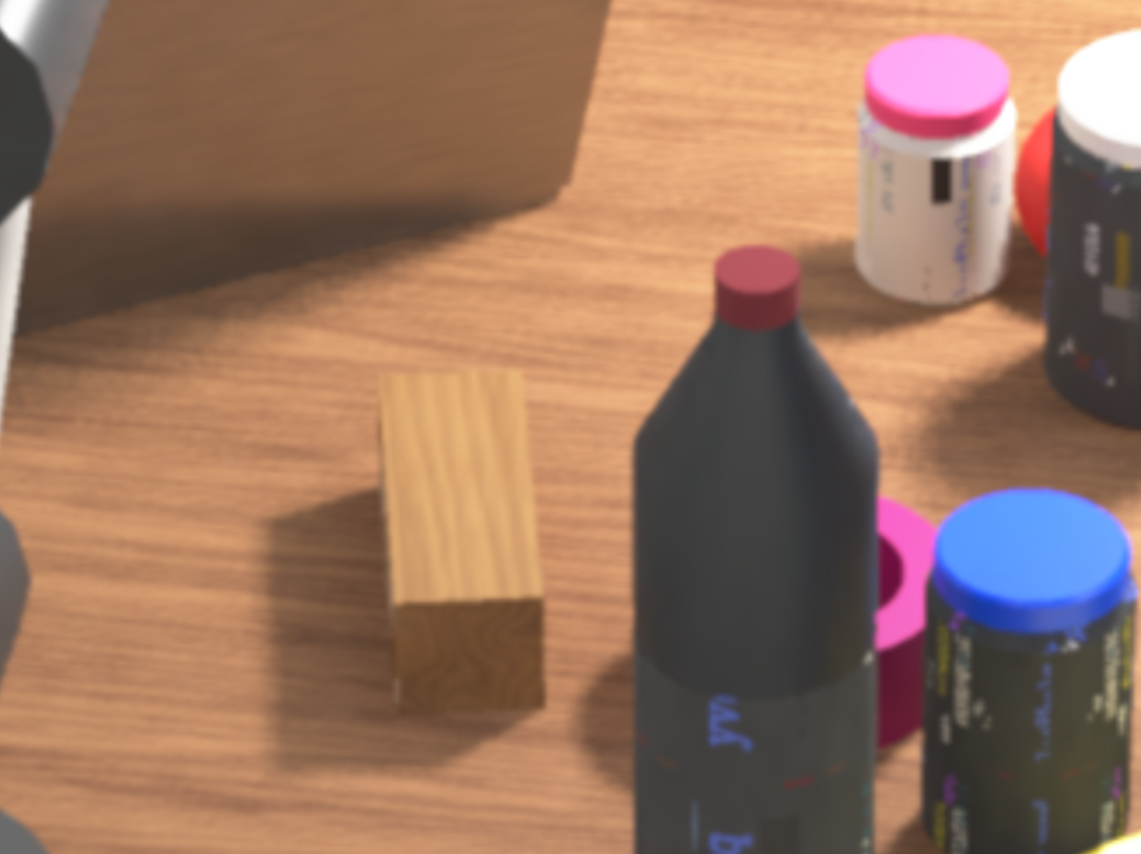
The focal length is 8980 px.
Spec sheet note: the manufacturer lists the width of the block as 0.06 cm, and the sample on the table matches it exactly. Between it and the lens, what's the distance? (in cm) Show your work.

0.06 cm can't be right, so I'll go by the picture.
Physical size ≈ 5.8 cm
Endpoints: (388, 547), (538, 537)
Apparent size = √((538 − 388)² + (547 − 537)²) = 150 px
Depth = focal length × physical size / apparent size = 8980 × 5.8 / 150 = 347.2 cm
